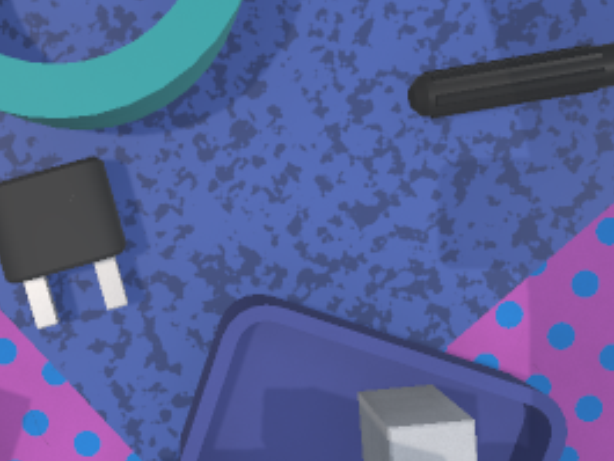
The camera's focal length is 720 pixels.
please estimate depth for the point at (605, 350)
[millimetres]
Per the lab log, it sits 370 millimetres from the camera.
370
